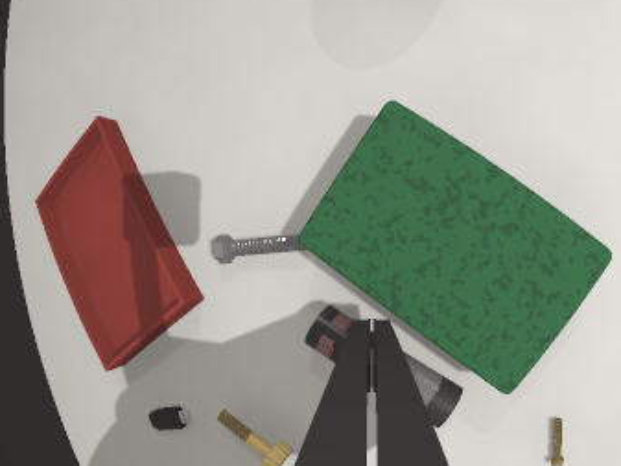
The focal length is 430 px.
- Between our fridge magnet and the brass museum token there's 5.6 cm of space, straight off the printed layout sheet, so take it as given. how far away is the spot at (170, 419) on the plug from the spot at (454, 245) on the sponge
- Just about 18.8 cm.
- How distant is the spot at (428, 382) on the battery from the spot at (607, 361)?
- approx 8.3 cm
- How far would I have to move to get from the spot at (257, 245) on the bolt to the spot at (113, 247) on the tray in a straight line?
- 10.8 cm
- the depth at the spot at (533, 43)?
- 16.1 cm.
